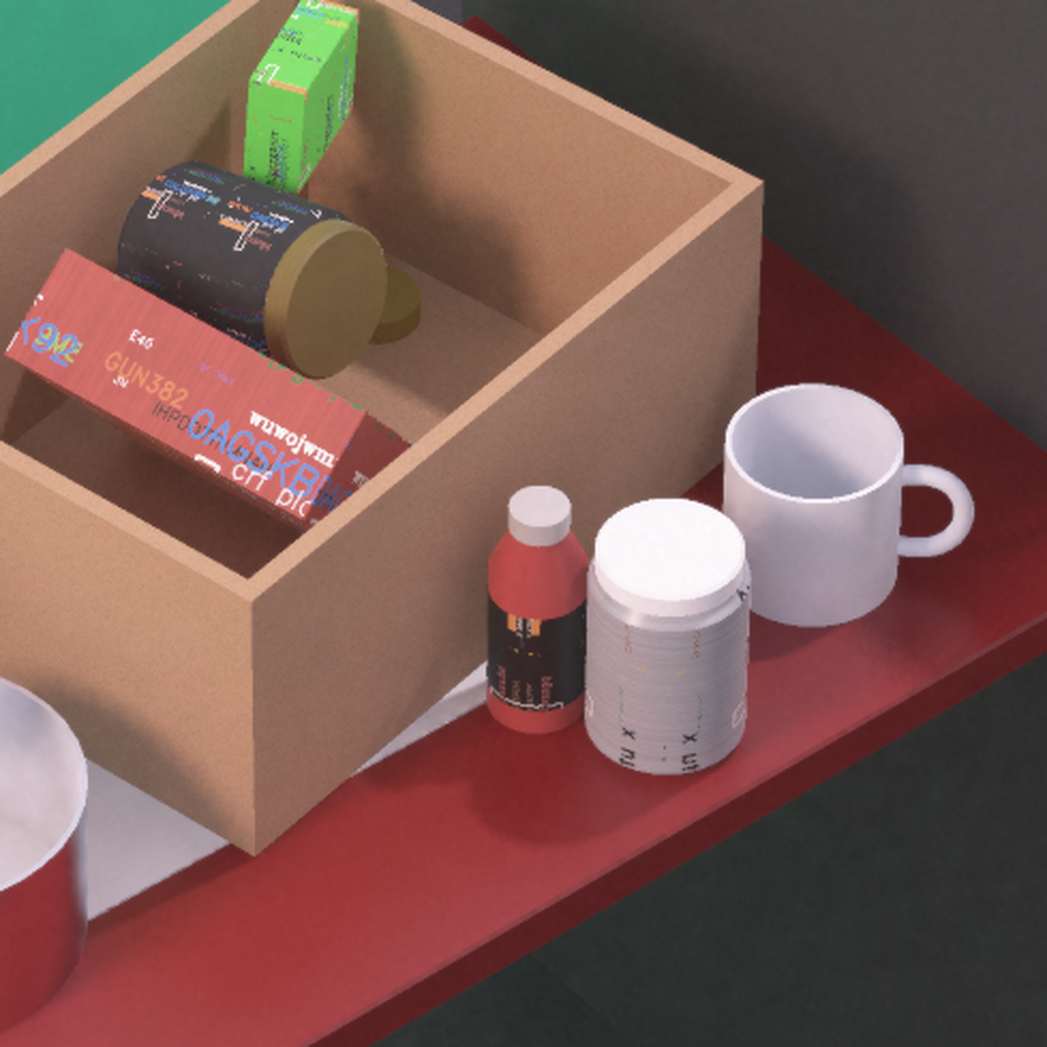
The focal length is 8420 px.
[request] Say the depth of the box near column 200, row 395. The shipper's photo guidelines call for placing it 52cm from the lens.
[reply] 415cm.
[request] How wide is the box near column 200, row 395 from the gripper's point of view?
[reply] 7cm.
